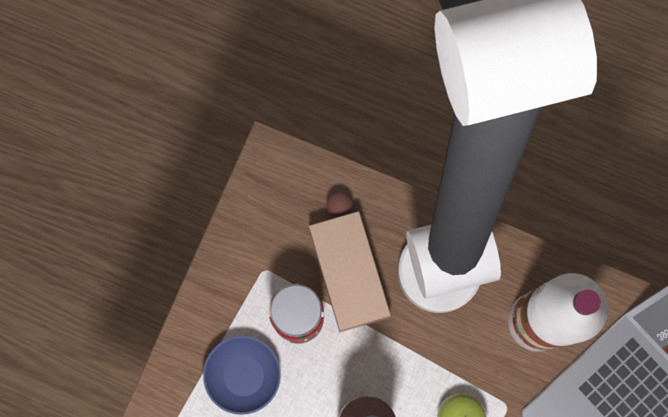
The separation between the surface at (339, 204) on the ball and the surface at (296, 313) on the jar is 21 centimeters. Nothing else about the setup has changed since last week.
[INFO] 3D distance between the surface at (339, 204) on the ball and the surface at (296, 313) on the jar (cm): 21
